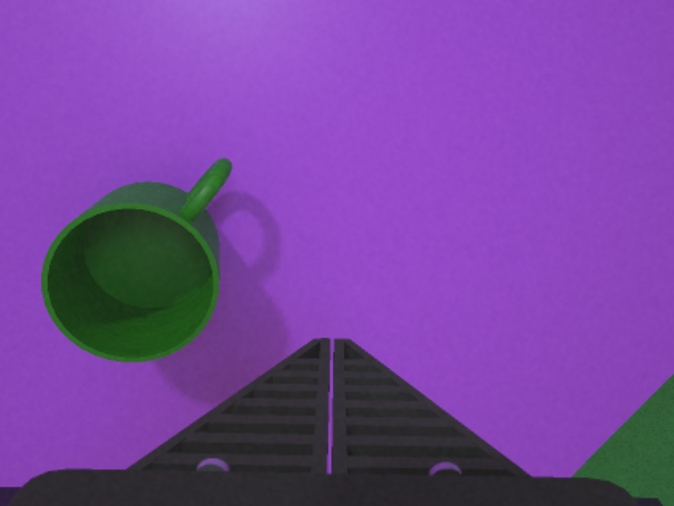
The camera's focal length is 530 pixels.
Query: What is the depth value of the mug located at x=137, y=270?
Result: 0.352 metres
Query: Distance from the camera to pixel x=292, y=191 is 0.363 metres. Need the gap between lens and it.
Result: 0.363 metres
